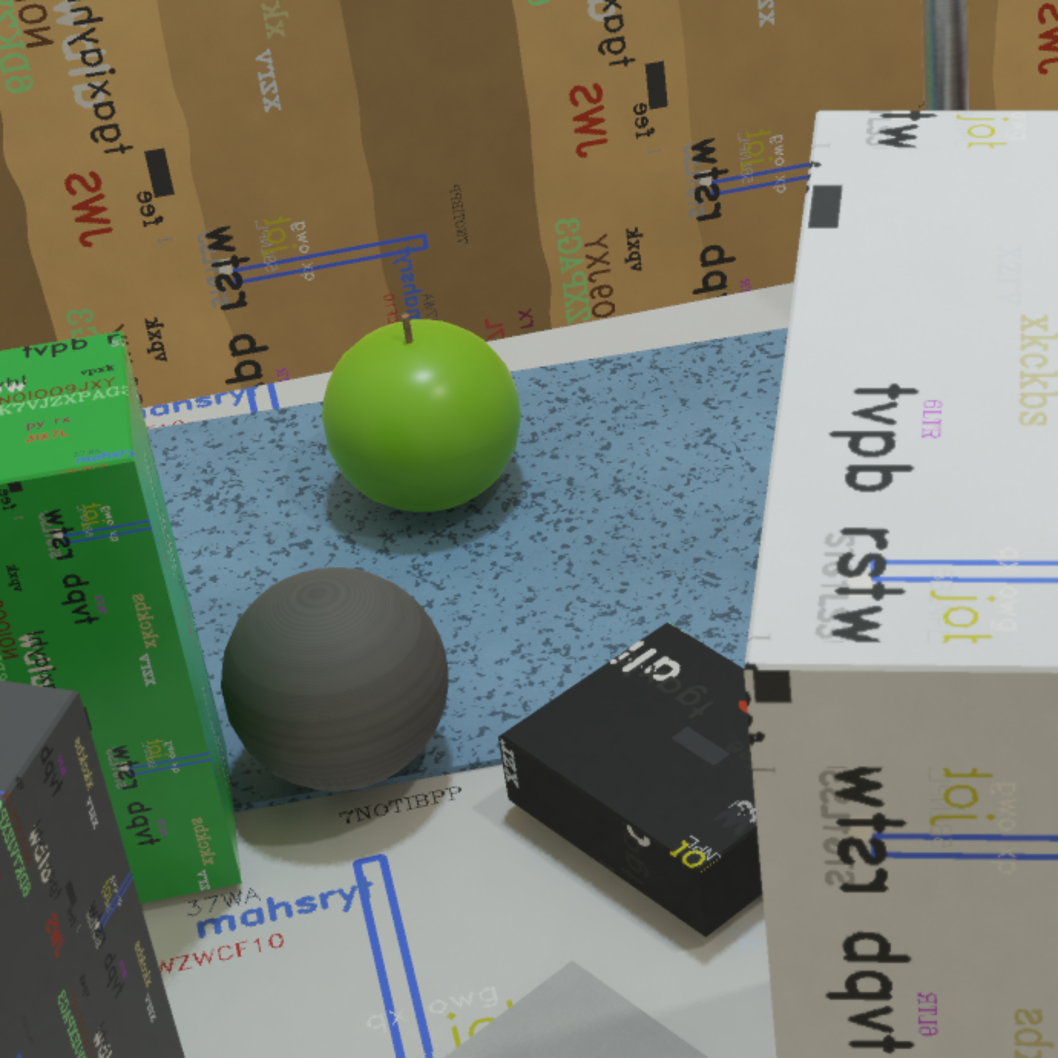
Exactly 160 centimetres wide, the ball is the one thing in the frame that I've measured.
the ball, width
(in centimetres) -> It looks closer to 6.5 centimetres, so I'd double-check that 160 centimetres.
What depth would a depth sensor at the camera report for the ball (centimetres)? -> 80.6 centimetres
